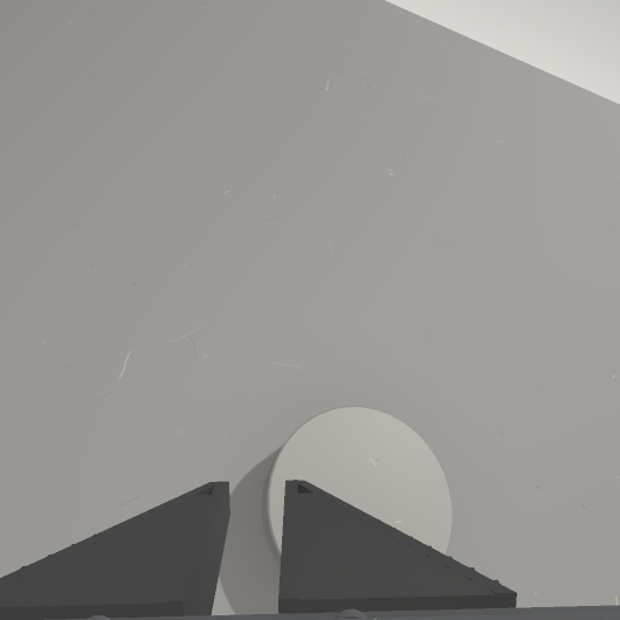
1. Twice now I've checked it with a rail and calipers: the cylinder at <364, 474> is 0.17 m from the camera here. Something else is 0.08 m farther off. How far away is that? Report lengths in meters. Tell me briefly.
It works out to 0.25 m.
